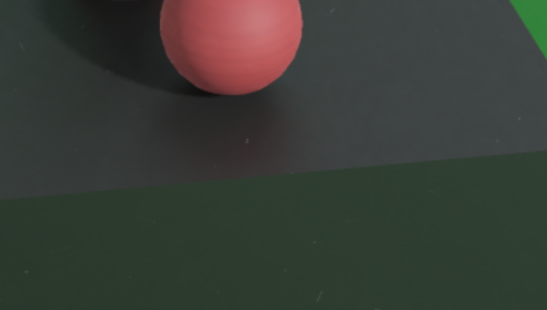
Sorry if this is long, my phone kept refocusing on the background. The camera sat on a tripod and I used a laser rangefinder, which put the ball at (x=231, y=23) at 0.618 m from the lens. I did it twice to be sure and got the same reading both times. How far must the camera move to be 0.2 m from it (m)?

0.418 m.

